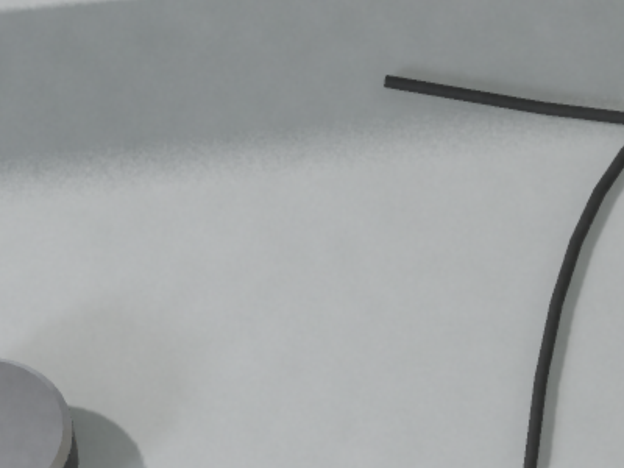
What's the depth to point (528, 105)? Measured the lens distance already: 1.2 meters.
1.2 meters.
